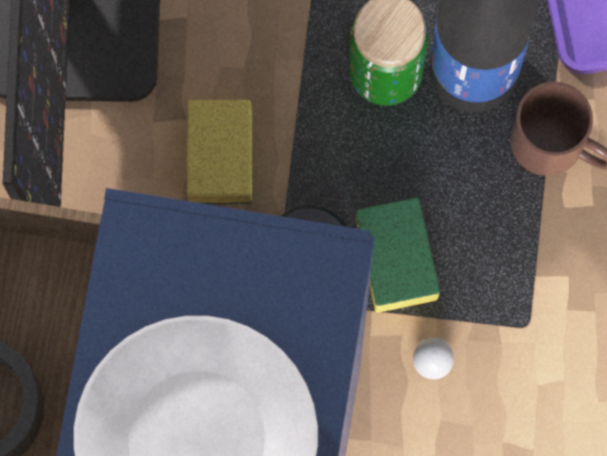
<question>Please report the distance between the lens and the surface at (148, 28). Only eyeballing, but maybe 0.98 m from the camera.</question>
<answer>Its depth is about 2.51 m.</answer>
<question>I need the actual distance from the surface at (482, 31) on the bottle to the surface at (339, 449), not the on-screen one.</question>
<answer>Just about 0.56 m.</answer>
